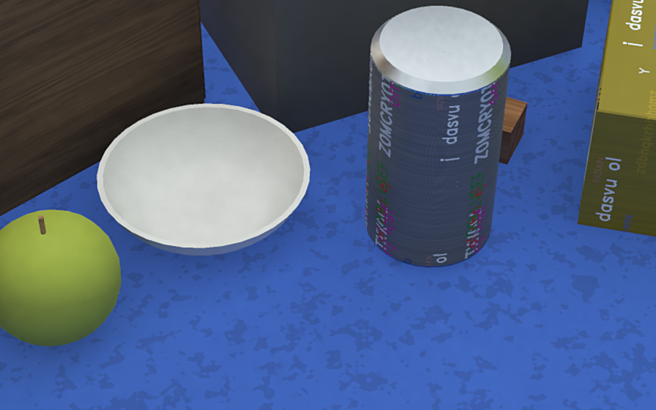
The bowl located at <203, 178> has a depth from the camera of 78.9 cm.
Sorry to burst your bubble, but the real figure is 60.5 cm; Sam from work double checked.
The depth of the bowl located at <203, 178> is 60.5 cm.
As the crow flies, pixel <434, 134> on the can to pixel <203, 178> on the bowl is 12.3 cm.
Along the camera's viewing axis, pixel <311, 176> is 61.1 cm out.
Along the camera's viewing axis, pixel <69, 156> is 60.2 cm out.
